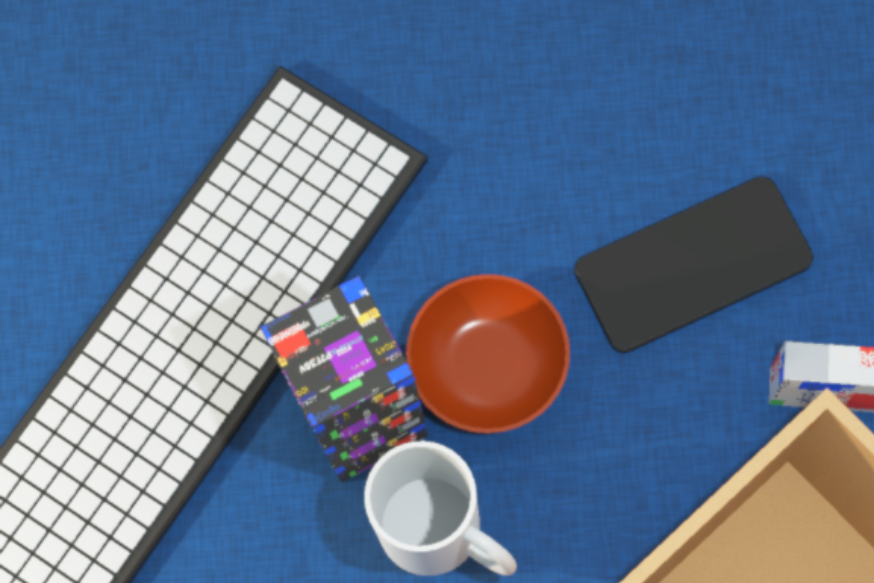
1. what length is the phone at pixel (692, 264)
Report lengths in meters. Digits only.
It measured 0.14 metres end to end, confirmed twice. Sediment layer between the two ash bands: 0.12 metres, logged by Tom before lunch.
0.14
